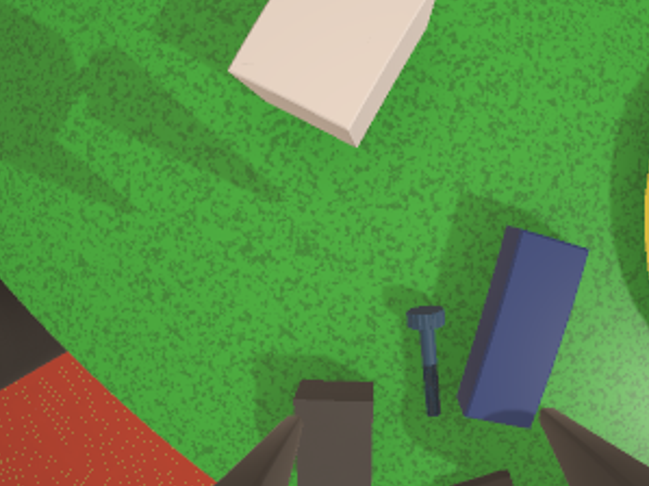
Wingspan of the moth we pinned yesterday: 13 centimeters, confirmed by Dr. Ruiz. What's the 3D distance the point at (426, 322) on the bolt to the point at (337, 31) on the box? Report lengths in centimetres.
13.9 centimeters
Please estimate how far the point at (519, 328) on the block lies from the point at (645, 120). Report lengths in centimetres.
13.9 centimeters
